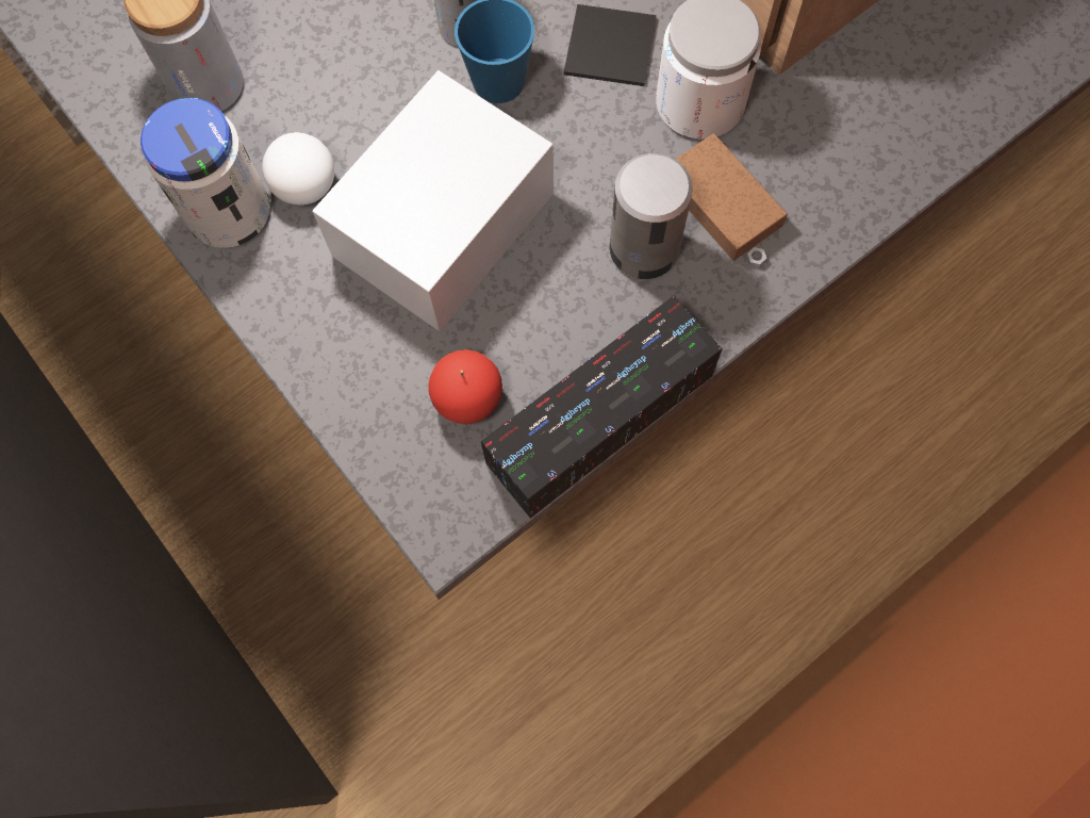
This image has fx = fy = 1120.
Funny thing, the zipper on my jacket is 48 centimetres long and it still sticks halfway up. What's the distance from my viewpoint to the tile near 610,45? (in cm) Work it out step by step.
Actual span ≈ 8.1 cm
Endpoints: (570, 39), (649, 50)
Span in pixels = √((649 - 570)² + (50 - 39)²) = 80 px
Depth = focal length · actual span / span in pixels = 1120 · 8.1 / 80 = 113.4 cm
